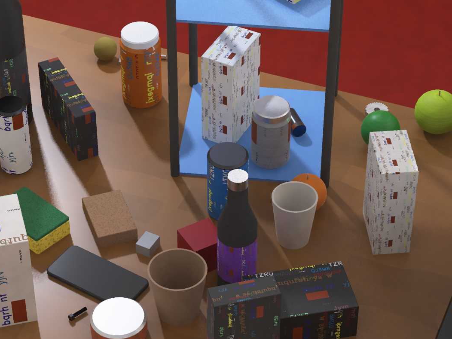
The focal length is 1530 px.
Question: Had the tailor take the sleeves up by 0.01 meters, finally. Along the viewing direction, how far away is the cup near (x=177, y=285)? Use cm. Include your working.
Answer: Real size: about 8.1 cm
Edges: (153, 293), (205, 280)
Apparent size = sqrt((205 - 153)^2 + (293 - 280)^2) = 54 px
Depth = focal length * real size / apparent size = 1530 * 8.1 / 54 = 229.5 cm
